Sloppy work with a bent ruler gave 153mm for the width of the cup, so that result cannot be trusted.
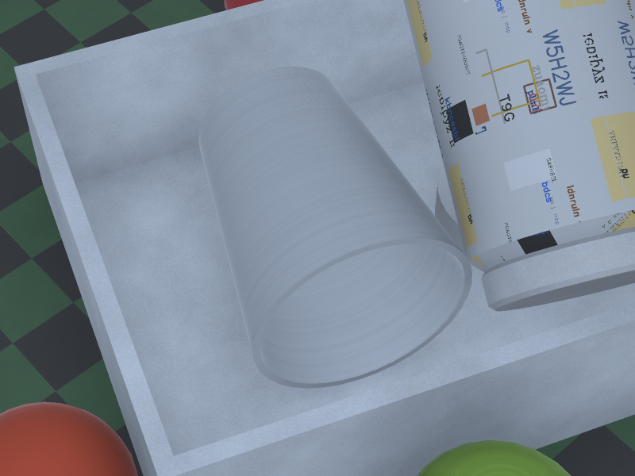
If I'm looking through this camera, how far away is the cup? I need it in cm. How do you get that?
Actual size: about 7.7 cm
Endpoints: (225, 247), (420, 197)
Apparent size = sqrt((420 - 225)^2 + (247 - 197)^2) = 201 px
Focal length: about 1430 px
Depth = focal length * actual size / apparent size = 1430 * 7.7 / 201 = 54.8 cm
